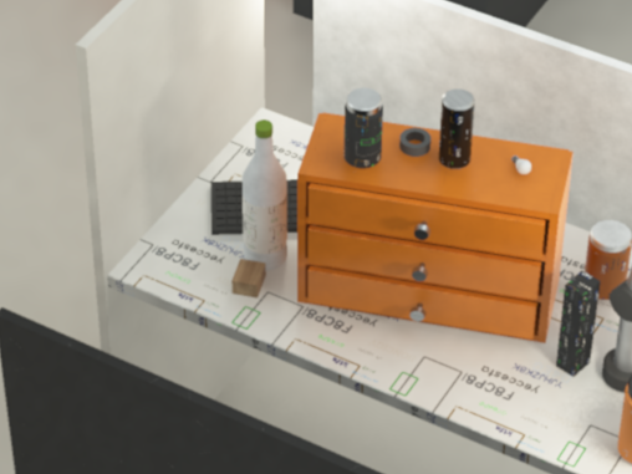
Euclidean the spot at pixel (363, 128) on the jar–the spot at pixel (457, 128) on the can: 0.5 feet.
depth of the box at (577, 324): 12.3 feet.
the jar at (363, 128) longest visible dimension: 0.4 feet.
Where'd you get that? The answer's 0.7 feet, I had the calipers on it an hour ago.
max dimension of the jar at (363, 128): 0.7 feet.
